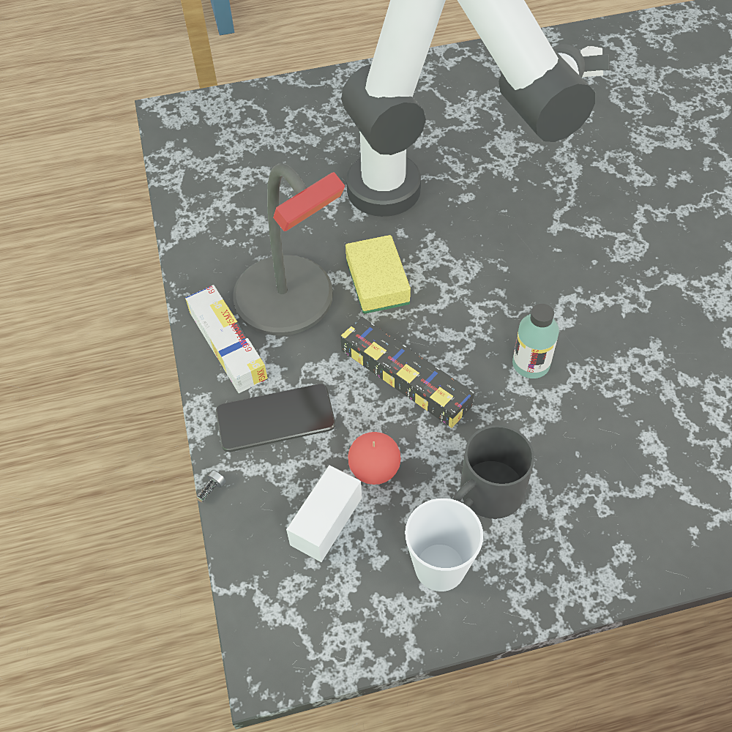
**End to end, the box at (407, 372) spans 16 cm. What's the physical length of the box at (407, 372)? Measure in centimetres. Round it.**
16 cm.

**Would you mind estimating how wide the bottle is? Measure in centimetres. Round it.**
4 cm.

